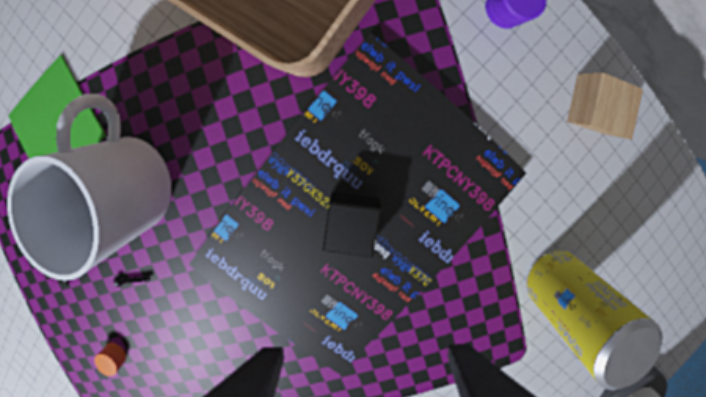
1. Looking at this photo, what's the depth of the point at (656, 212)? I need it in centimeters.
about 32.6 cm
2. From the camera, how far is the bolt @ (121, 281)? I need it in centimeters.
about 33.9 cm
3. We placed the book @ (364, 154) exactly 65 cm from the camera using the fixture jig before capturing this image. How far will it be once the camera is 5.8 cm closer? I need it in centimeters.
59.2 cm
